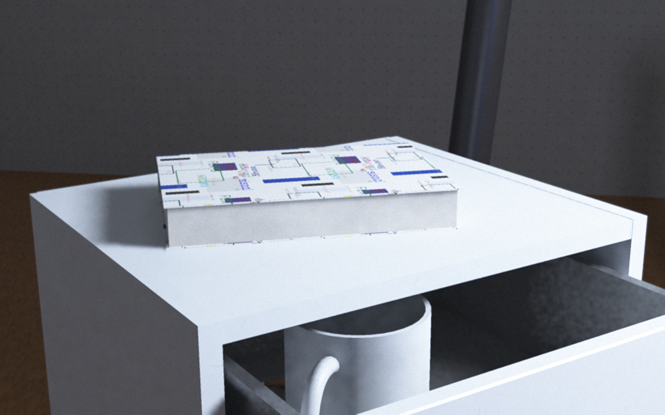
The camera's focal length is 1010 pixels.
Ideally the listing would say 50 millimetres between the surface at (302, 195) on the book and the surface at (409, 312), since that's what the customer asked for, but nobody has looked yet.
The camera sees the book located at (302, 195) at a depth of 618 millimetres.
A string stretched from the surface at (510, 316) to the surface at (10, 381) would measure 2335 millimetres.
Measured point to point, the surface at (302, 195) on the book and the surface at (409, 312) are 96 millimetres apart.
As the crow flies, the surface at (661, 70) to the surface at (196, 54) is 2050 millimetres.
